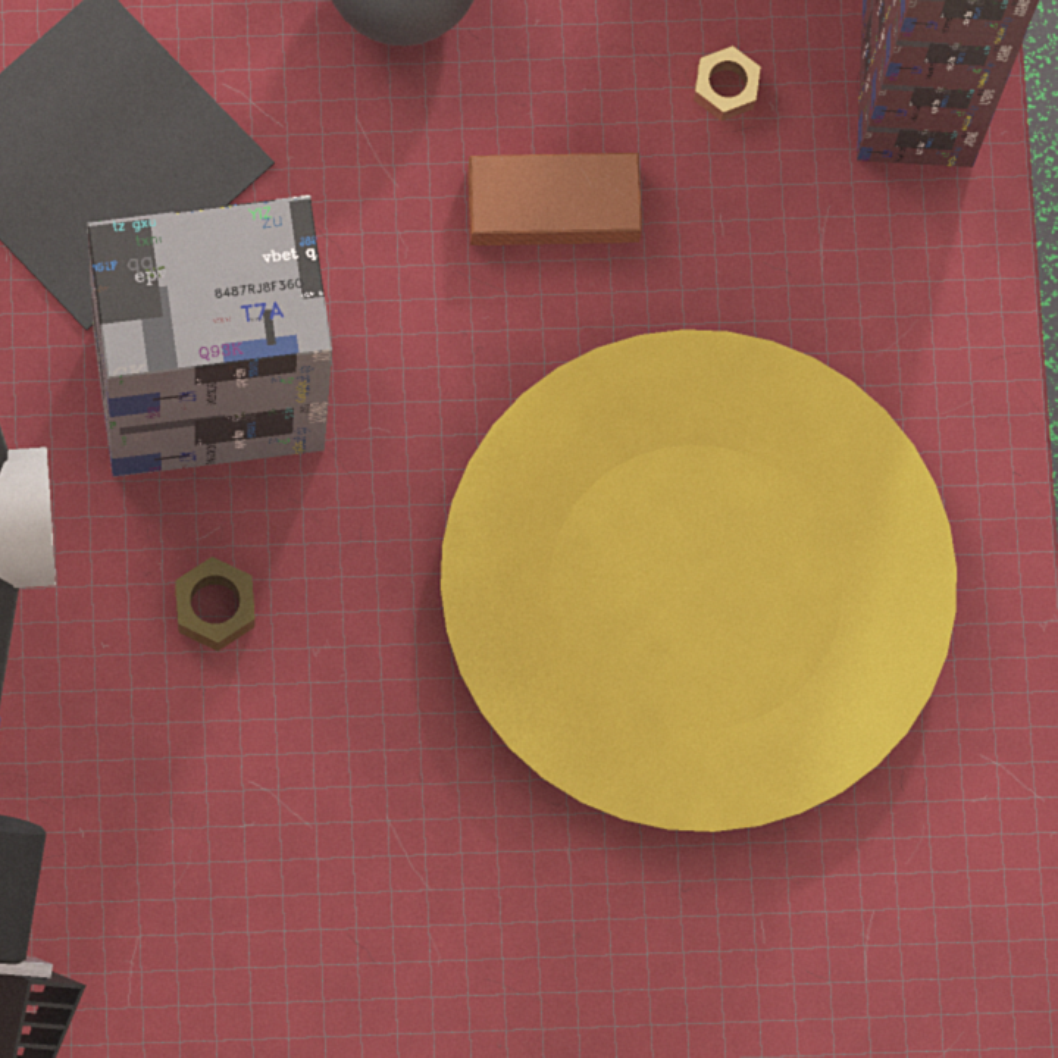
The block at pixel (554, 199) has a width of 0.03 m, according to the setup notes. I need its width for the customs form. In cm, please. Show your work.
Real span = 3.0 cm, as given
Answer: 3.0 cm
